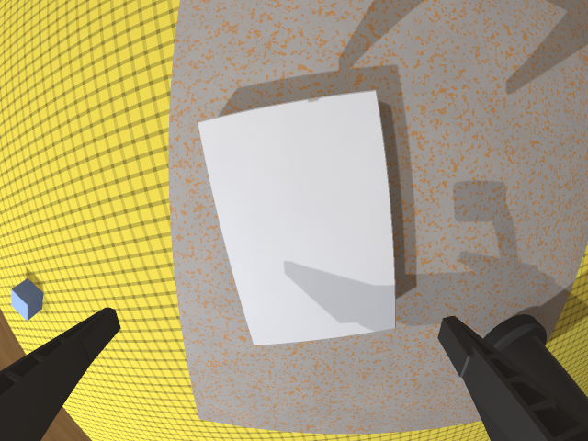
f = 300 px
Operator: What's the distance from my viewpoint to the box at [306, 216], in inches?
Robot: 7.1 inches
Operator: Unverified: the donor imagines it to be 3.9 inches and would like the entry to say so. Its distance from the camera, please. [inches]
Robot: 7.1 inches
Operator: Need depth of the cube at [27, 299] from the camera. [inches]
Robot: 9.2 inches
